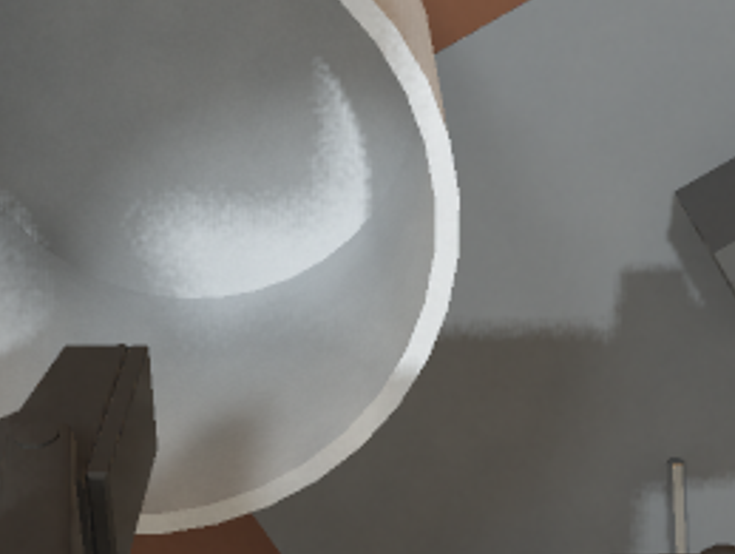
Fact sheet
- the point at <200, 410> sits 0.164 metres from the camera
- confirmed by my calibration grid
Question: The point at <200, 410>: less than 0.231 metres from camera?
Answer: Yes.

